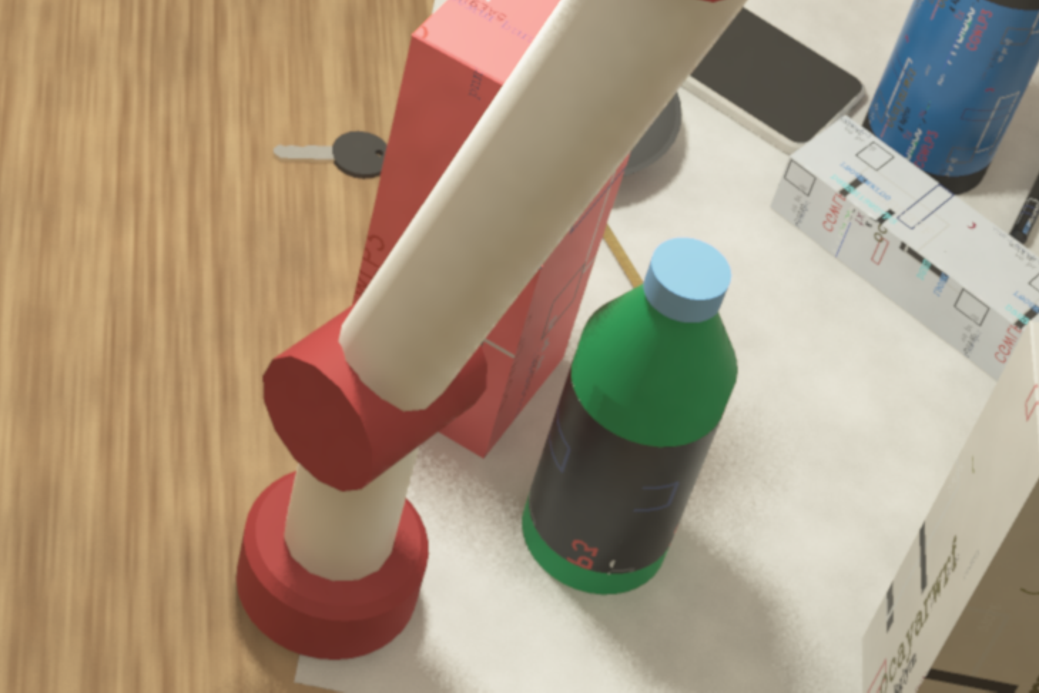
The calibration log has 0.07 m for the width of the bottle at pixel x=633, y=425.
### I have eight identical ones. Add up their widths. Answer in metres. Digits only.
0.56

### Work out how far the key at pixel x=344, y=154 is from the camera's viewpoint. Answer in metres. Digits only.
1.32

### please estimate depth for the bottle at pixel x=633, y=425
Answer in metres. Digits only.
1.06

